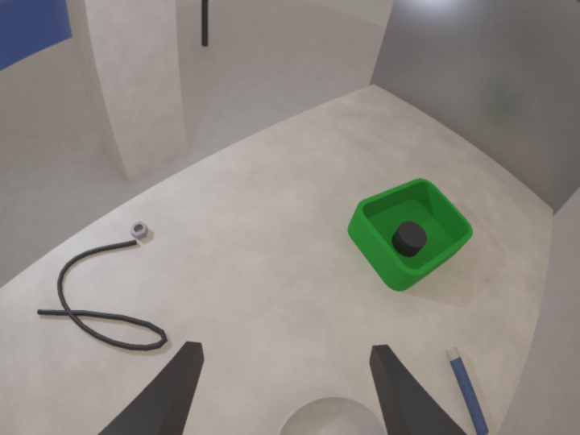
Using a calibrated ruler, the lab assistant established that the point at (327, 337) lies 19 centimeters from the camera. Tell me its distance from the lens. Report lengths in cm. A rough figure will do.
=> 19 centimeters
